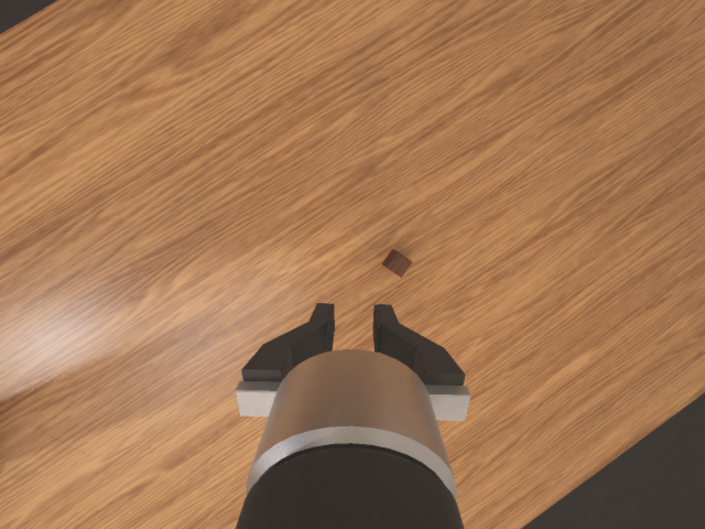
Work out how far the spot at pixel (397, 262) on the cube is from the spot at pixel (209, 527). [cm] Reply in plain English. Straight line: 37.3 centimetres.
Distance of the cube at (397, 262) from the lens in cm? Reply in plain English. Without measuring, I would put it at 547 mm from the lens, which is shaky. 27.3 centimetres or so.
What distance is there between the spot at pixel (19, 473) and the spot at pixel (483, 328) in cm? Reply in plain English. ~50.7 centimetres
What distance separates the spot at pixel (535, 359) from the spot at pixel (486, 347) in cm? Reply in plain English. 7.6 centimetres or so.
